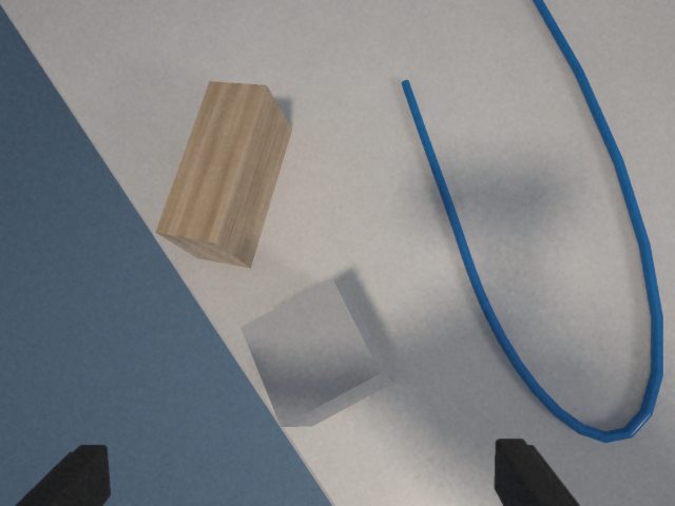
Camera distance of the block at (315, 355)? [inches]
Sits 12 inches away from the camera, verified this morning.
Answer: 12 inches
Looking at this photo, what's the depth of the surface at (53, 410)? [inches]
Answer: 72.5 inches
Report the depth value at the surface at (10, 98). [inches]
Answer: 95.5 inches
